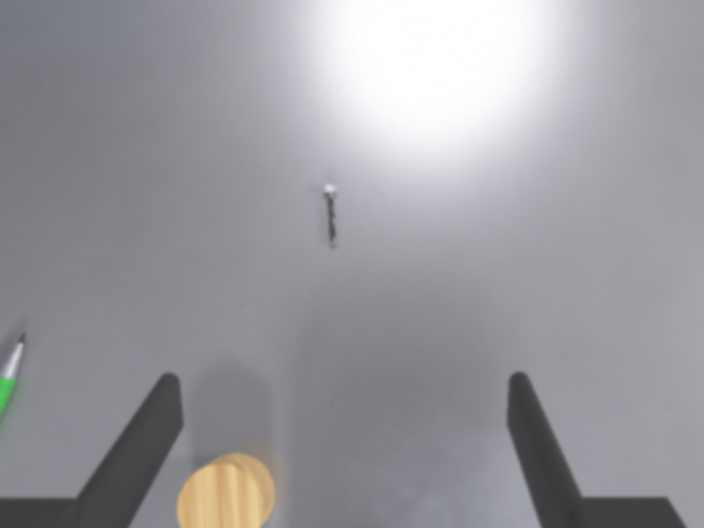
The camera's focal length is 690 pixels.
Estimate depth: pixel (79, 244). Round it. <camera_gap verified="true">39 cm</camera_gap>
39 cm
